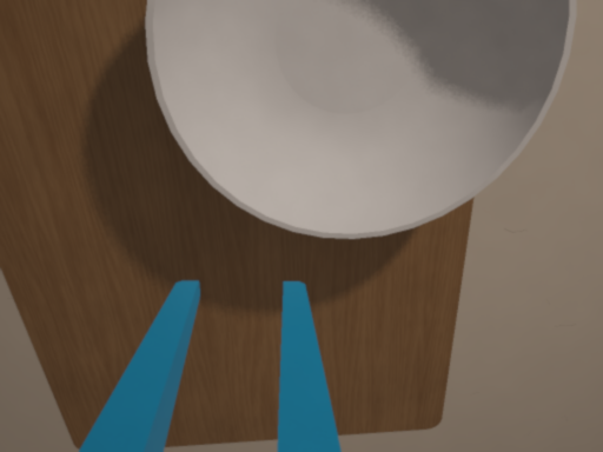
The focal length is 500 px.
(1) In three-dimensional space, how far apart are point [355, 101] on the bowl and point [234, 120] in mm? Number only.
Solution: 64
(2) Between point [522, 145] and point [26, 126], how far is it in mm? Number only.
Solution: 252
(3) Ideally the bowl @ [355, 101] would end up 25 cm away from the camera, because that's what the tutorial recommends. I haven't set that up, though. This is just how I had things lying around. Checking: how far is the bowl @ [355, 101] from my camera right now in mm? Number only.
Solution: 265
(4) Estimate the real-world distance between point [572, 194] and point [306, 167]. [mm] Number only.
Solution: 165
